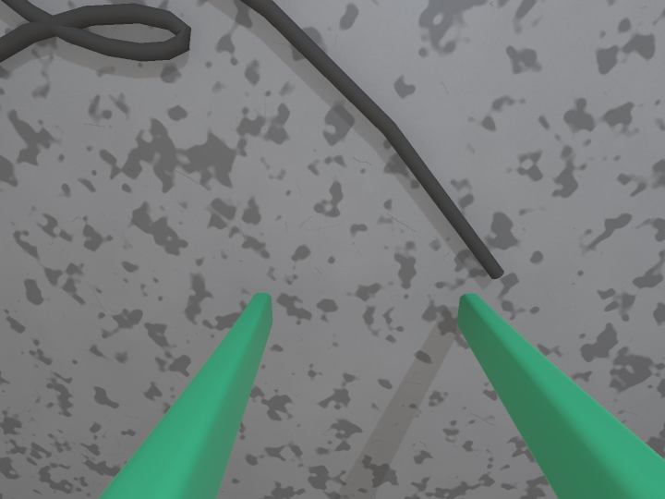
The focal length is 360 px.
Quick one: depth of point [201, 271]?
137 mm
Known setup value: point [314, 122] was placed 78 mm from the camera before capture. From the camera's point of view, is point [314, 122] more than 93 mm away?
no
